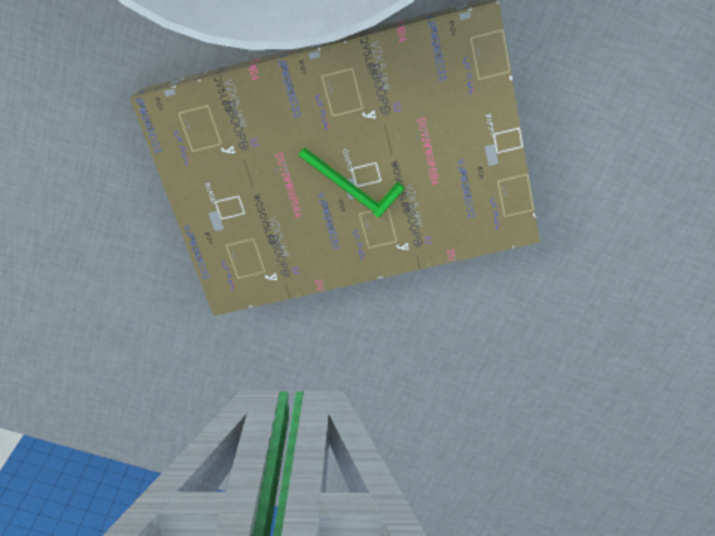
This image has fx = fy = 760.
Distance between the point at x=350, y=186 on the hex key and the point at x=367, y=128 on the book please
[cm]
3 cm
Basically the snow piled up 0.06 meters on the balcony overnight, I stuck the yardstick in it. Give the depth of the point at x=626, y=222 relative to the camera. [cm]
41.6 cm
